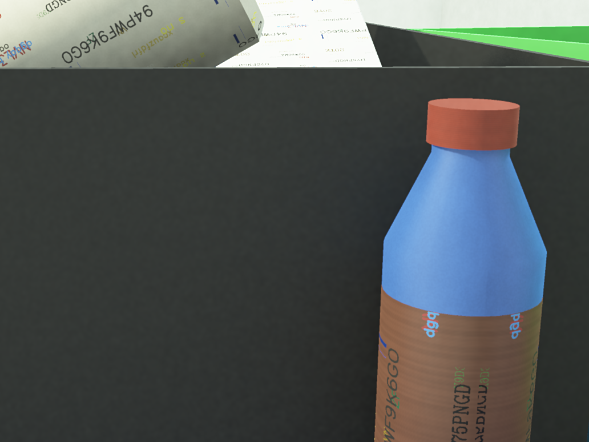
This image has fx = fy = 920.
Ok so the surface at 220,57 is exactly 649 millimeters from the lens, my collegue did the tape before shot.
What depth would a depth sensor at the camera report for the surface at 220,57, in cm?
64.9 centimeters
